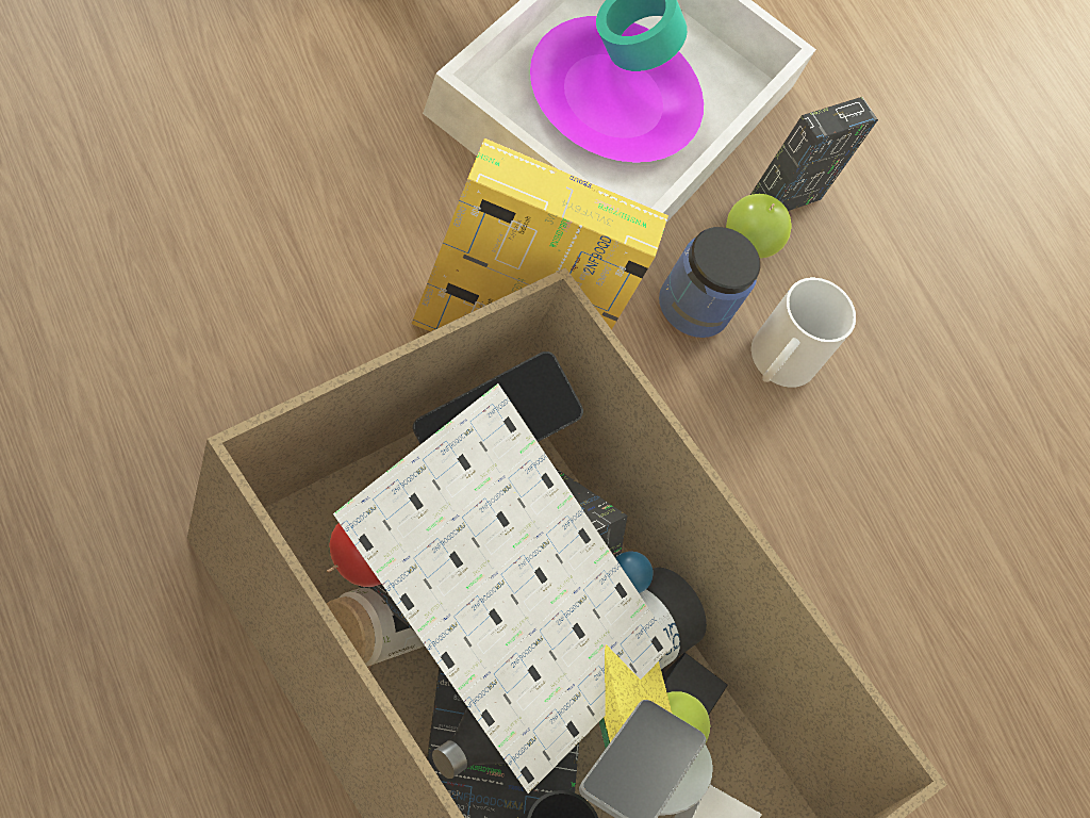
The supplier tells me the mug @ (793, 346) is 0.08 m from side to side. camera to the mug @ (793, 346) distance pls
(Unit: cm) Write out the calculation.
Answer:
Physical size ≈ 8.0 cm (your figure)
Opposite edges: (772, 312), (831, 356)
Apparent size = √((831 - 772)² + (356 - 312)²) = 74 px
Focal length ≈ 1650 px
Distance = focal length · physical size / apparent size = 1650 · 8.0 / 74 = 178.4 cm
